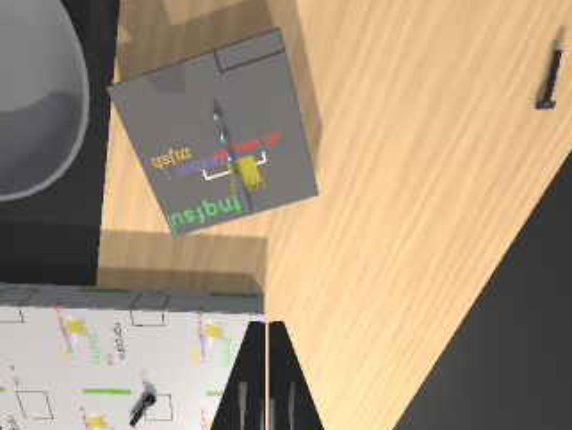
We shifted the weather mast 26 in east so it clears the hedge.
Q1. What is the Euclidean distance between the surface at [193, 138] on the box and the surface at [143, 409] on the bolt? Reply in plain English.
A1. That's roughly 8.2 in.

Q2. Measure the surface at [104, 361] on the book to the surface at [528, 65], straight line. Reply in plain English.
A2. It's about 13.5 in.

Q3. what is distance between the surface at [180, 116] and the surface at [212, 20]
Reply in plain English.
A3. It's about 2.2 in.

